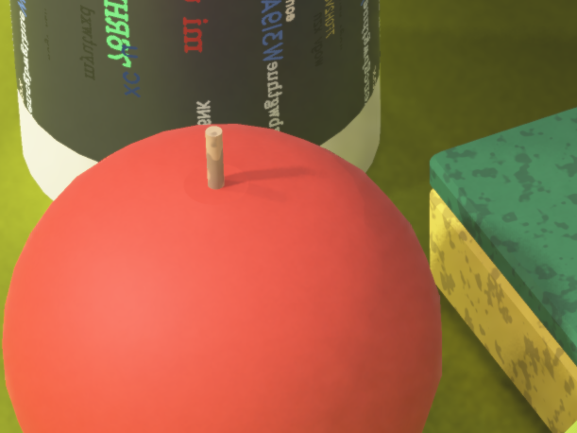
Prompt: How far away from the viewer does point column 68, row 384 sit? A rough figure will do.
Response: Maybe 0.64m.

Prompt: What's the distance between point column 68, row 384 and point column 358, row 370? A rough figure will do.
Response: ~0.04m

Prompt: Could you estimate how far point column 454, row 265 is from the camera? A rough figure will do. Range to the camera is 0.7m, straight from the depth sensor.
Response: The depth is 0.7m.

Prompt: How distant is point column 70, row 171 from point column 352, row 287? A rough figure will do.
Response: It comes to 0.1m.

